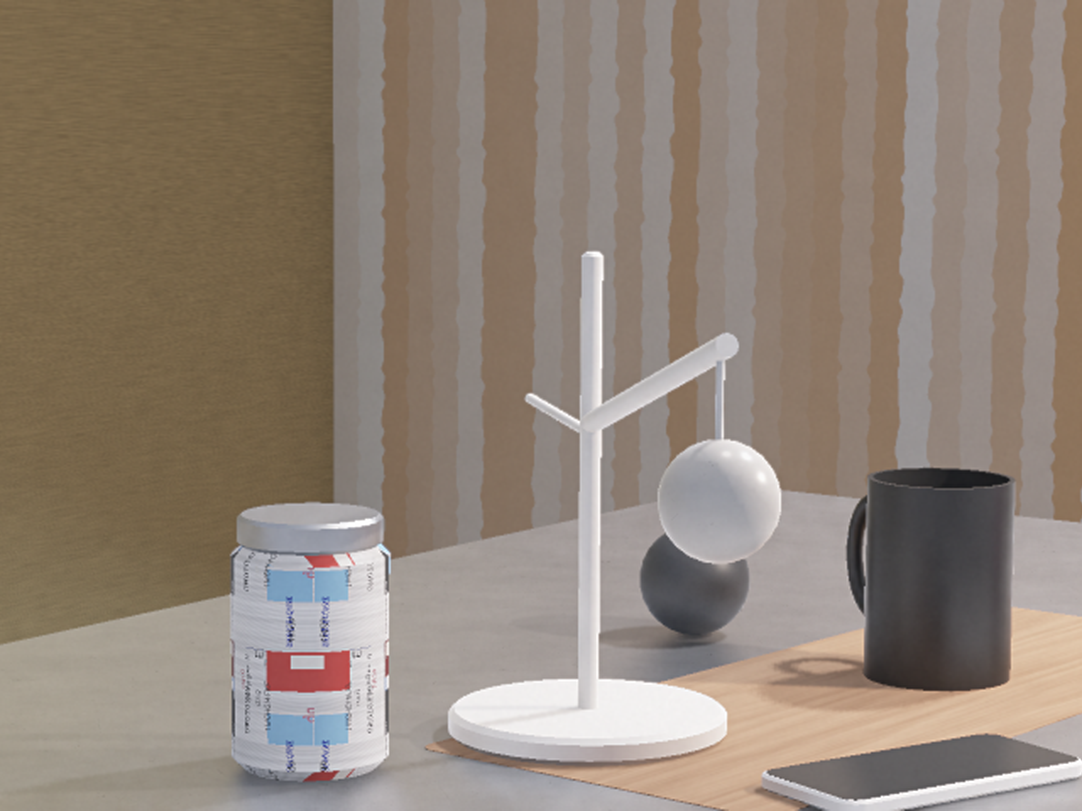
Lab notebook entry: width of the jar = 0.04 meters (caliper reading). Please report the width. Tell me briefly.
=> 0.04 meters, going by the figure you gave.
